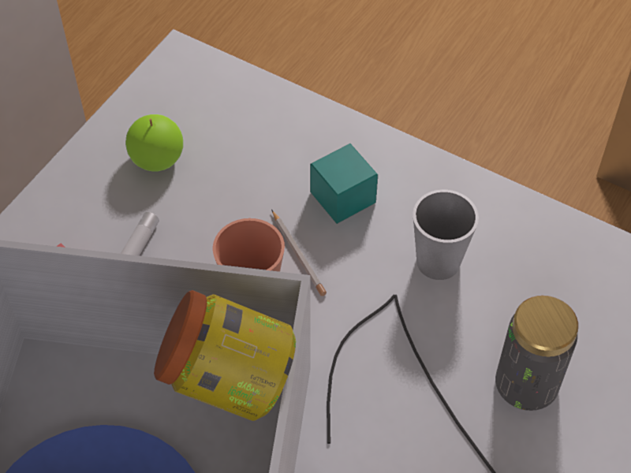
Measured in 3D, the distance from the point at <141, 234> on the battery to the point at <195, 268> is 0.22 metres.
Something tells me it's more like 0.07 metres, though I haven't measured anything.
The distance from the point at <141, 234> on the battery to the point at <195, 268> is 0.22 metres.
